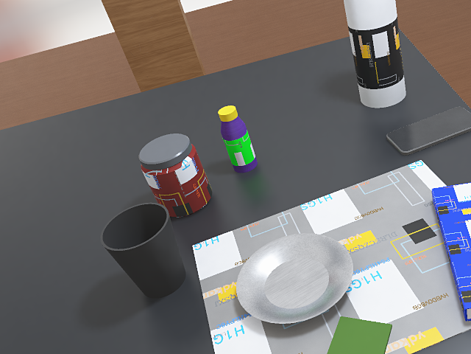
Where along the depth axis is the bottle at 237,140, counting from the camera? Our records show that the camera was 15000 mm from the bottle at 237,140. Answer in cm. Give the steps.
15000 mm can't be right, so I'll go by the picture.
Physical span ≈ 4.2 cm
Endpoints: (224, 143), (248, 135)
Span in pixels = √((248 − 224)² + (143 − 135)²) = 25 px
Focal length ≈ 530 px
Distance from the camera = focal length × physical span ÷ span in pixels = 530 × 4.2 ÷ 25 = 89.0 cm
